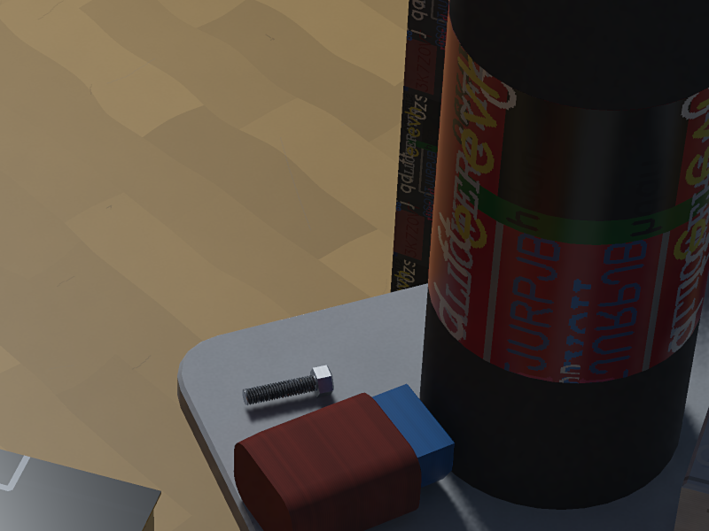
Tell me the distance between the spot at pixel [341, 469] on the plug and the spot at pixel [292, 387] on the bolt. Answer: The straight-line distance between the spot at pixel [341, 469] on the plug and the spot at pixel [292, 387] on the bolt is 0.043 m.
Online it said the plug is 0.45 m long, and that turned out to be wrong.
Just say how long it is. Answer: The longest visible dimension of the plug is 0.046 m.
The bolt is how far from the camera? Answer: Along the camera's viewing axis, the bolt is 0.669 m out.
